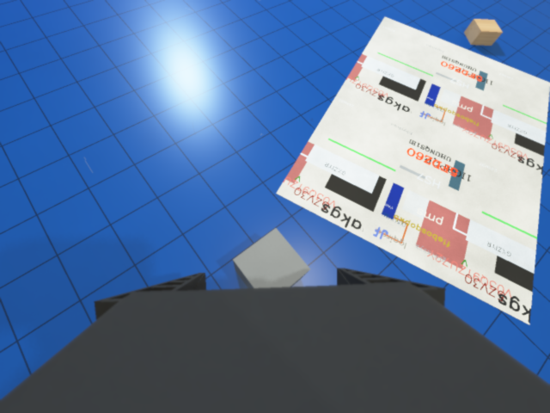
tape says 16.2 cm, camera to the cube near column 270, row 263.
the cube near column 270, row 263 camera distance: 16.2 cm
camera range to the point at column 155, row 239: 19.6 cm
